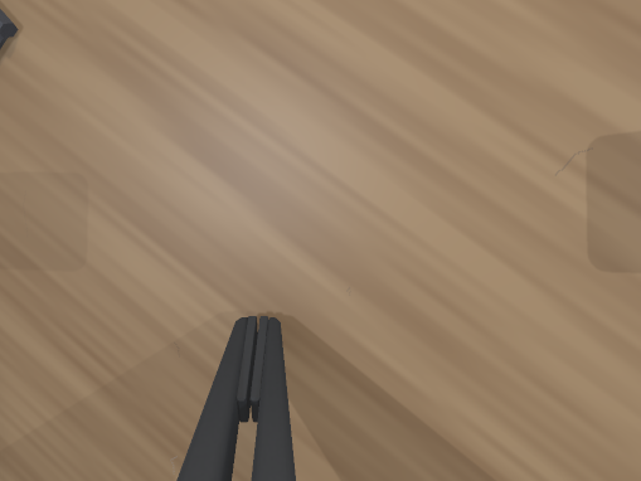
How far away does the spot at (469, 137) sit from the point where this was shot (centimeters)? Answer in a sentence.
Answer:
The distance from the camera to the spot at (469, 137) is 8.8 centimetres.
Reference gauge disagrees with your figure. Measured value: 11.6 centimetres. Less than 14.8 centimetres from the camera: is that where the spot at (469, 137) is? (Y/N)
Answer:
Y
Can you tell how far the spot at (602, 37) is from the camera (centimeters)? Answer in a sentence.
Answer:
Relative to the camera, the spot at (602, 37) sits at a depth of 10.6 centimetres.
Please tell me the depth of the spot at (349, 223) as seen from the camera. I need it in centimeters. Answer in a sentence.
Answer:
In camera coordinates, the spot at (349, 223) has a depth of 12.6 centimetres.
